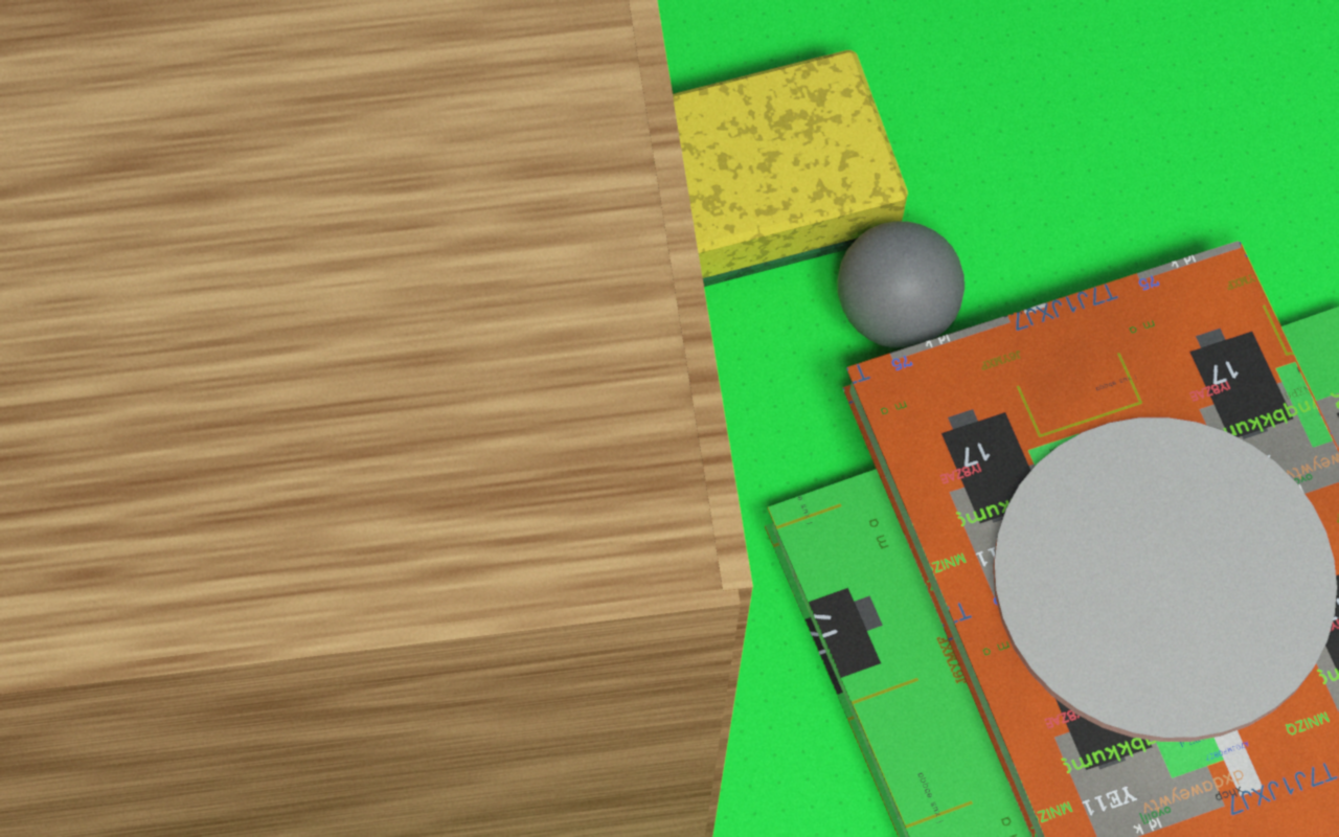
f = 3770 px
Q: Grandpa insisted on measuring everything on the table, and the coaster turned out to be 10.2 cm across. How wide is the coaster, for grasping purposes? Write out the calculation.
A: Actual size = 10.2 cm (as stated)
So the width is 10.2 cm.
